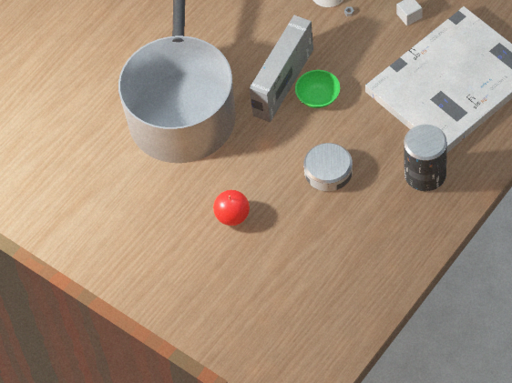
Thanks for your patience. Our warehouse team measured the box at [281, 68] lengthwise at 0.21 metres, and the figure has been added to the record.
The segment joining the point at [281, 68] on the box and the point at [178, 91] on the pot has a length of 0.22 metres.
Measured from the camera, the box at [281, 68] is 3.4 metres away.
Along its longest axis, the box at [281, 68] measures 0.21 metres.
